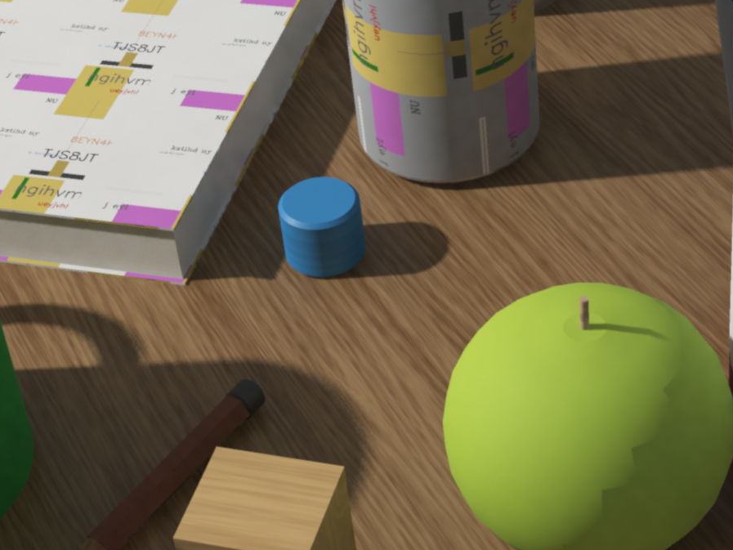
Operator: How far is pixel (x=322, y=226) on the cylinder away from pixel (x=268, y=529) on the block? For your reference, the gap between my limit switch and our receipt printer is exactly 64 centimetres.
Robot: About 15.6 centimetres.
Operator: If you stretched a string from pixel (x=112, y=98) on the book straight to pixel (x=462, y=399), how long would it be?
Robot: About 23.8 centimetres.
